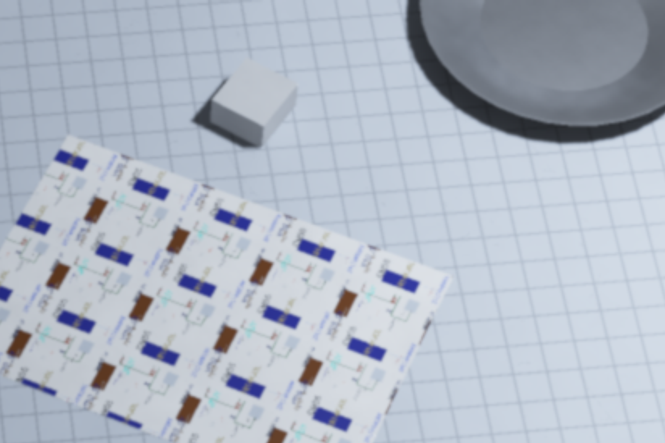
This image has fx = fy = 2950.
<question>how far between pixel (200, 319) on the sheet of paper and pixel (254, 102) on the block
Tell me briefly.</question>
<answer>Straight line: 0.18 meters.</answer>
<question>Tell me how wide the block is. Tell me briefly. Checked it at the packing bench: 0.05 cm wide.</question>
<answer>About 0.05 meters, going by the photo. Is 0.05 cm a typo?</answer>
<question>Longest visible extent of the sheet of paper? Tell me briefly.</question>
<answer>Roughly 0.29 meters.</answer>
